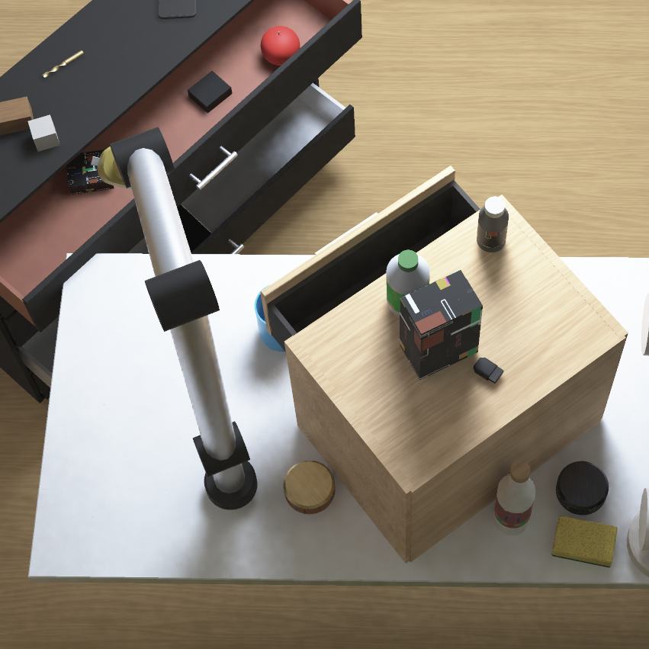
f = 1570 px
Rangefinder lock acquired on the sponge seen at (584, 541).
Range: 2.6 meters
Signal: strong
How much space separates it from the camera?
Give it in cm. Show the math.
Depth: about 260.0 cm, as given
No estimate is needed, so the answer is 260.0 cm.
